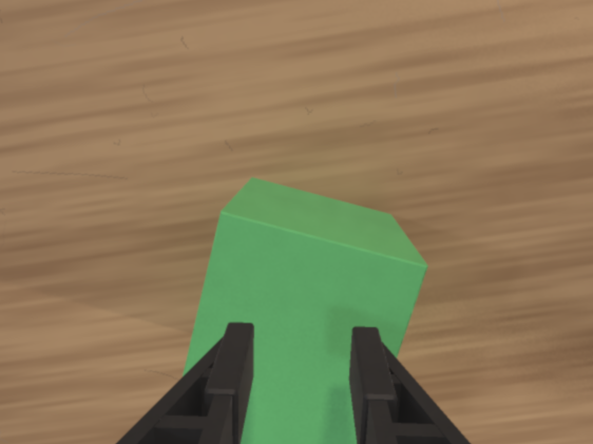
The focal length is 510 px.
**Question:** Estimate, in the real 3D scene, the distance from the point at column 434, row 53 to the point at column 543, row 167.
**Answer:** 54 millimeters

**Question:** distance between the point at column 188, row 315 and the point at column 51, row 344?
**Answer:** 54 millimeters

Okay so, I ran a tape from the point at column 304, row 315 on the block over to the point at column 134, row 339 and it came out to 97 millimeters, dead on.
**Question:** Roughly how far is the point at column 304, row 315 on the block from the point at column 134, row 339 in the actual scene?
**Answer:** 97 millimeters

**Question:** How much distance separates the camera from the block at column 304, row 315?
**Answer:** 124 millimeters

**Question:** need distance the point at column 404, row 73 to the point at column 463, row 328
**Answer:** 95 millimeters

